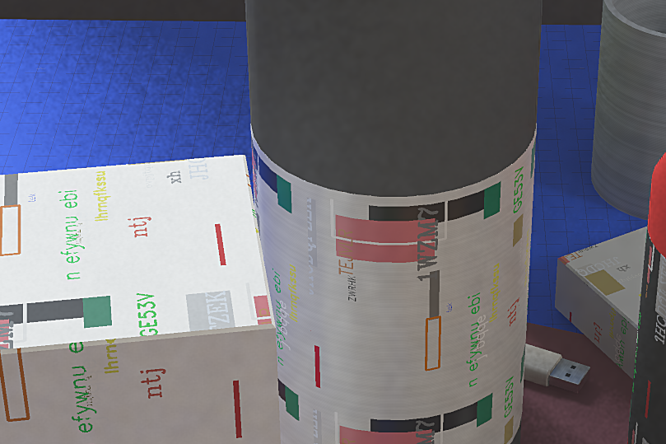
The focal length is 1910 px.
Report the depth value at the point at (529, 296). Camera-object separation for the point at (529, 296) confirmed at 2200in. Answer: Roughly 30.5in. The 2200in figure must have the wrong number or unit.
